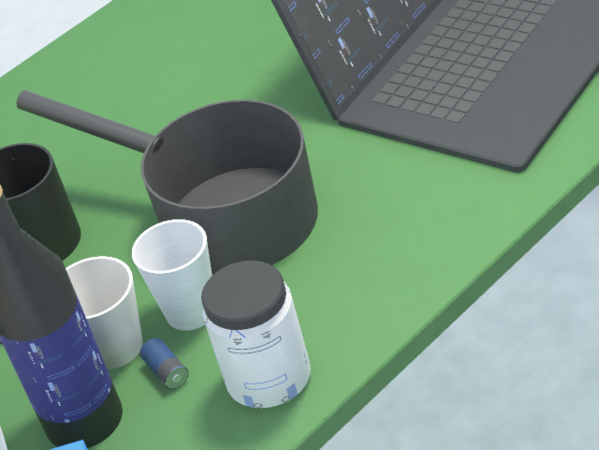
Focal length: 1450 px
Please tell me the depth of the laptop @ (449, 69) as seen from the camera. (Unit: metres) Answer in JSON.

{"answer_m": 1.64}

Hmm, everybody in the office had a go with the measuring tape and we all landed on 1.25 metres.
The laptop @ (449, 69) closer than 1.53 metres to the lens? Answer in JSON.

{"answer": true}

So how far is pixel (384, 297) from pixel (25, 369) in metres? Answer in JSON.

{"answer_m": 0.27}

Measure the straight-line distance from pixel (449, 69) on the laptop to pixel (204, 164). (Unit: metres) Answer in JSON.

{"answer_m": 0.23}

